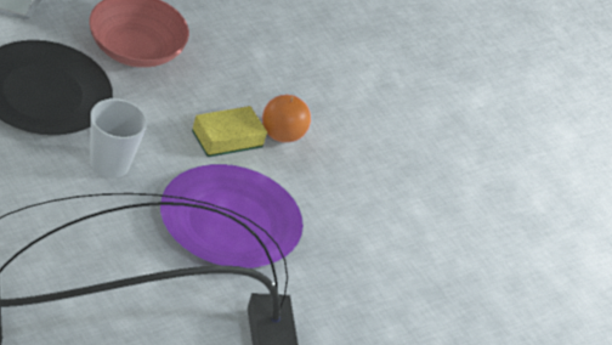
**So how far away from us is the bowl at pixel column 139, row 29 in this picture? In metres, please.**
4.22 meters, roughly.

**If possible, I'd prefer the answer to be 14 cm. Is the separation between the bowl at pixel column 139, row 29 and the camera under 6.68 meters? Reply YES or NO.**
YES

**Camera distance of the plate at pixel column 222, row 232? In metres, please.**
I'd estimate 3.94 meters.

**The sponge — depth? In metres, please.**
4.05 meters or so.

